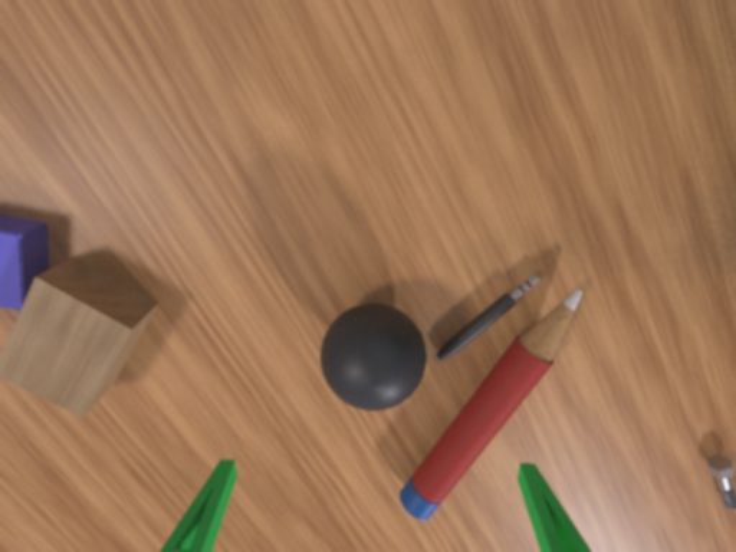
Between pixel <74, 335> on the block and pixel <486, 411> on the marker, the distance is 17.2 centimetres.
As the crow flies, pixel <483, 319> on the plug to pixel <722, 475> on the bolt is 14.3 centimetres.
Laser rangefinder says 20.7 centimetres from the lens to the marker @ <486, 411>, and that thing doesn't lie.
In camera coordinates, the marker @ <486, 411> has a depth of 20.7 centimetres.
